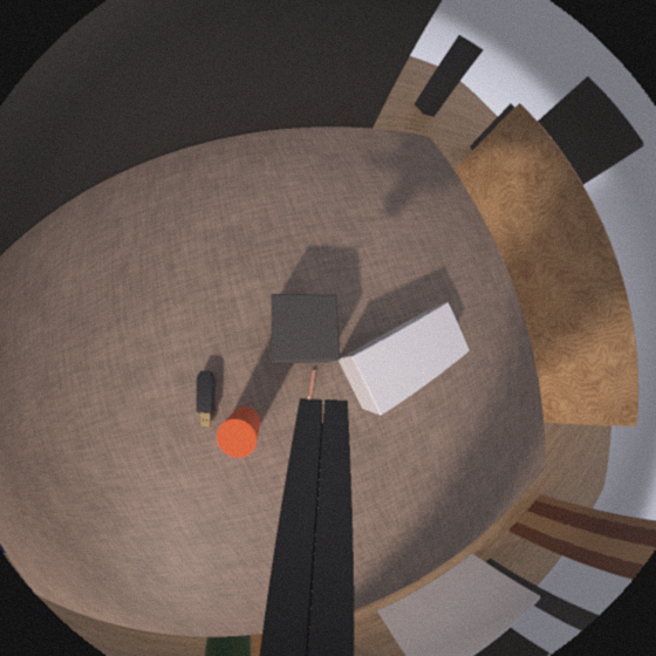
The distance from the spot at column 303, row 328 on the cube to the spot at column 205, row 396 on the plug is 99 mm.
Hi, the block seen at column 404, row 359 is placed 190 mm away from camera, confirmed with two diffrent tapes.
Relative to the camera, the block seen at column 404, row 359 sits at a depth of 190 mm.
